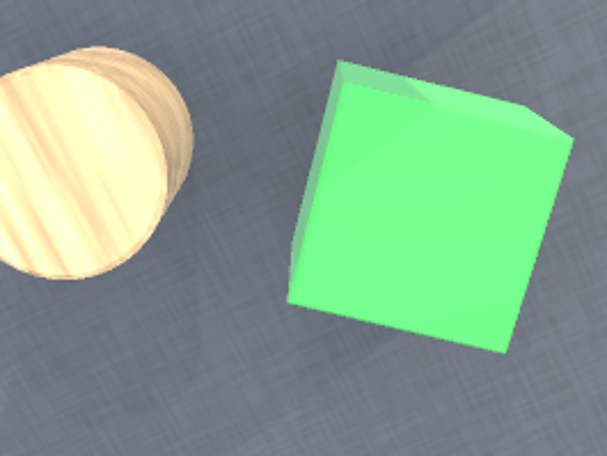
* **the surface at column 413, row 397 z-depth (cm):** 19.8
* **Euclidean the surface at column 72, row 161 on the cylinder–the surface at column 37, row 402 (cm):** 7
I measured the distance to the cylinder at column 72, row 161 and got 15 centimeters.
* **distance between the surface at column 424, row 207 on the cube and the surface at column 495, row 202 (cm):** 1.1
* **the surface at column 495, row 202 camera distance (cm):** 15
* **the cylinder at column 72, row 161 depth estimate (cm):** 15
